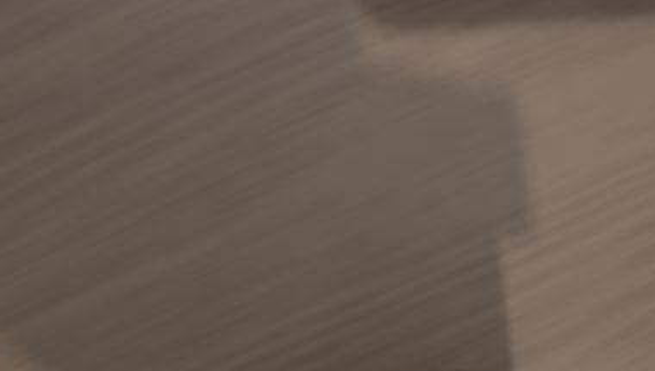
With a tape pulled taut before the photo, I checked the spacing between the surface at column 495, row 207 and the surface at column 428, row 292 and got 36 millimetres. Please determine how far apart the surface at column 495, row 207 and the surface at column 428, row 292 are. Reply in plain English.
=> 36 millimetres, as you mentioned.
